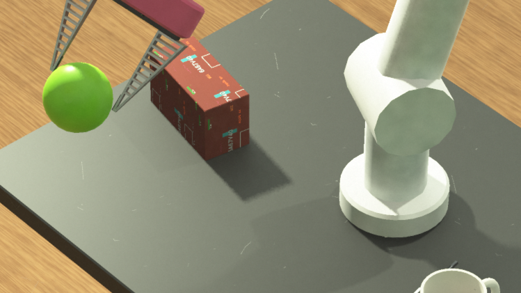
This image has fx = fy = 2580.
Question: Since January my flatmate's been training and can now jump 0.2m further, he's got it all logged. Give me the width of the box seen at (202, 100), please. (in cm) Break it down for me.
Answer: Depth ≈ 311.8 cm
Endpoints: (169, 64), (243, 145)
Size in the image = sqrt((243 - 169)^2 + (145 - 64)^2) = 110 px
Real size = depth * size in the image / focal length = 311.8 * 110 / 2580 = 13.3 cm
